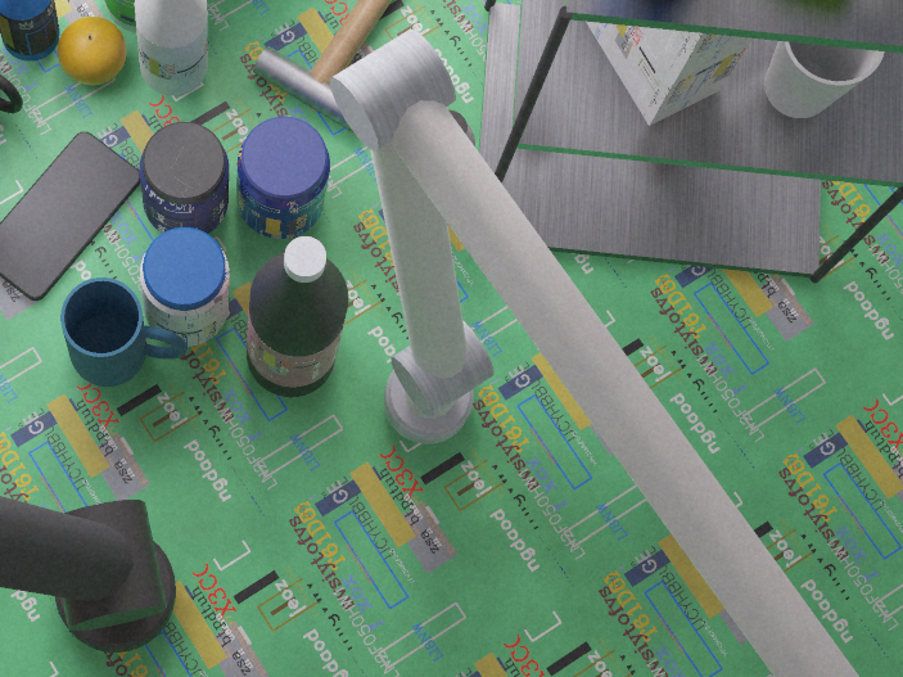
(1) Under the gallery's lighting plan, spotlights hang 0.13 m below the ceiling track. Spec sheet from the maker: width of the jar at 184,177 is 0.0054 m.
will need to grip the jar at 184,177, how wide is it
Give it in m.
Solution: About 0.07 m, going by the photo. Is 0.0054 m a typo?
